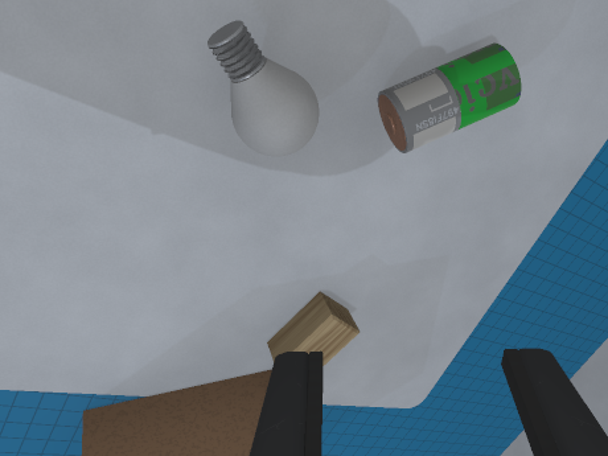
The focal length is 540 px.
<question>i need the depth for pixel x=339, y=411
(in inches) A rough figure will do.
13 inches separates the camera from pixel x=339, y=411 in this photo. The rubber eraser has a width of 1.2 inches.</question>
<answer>13 inches, going by the figure you gave.</answer>
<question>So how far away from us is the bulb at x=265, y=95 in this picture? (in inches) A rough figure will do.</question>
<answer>That's 7 inches.</answer>
